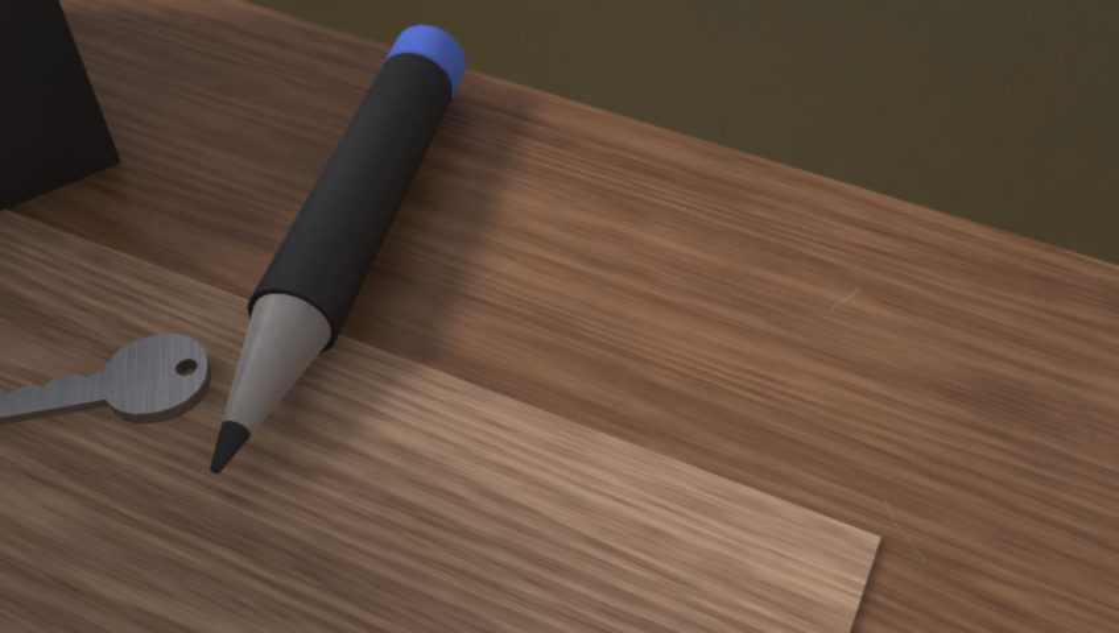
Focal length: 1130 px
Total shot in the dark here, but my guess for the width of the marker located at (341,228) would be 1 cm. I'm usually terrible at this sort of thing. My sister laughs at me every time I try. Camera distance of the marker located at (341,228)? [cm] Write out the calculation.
Real size ≈ 1.7 cm
Edges: (288, 231), (368, 271)
Size in the image = √((368 − 288)² + (271 − 231)²) = 89 px
Depth = focal length × real size ÷ size in the image = 1130 × 1.7 ÷ 89 = 21.6 cm
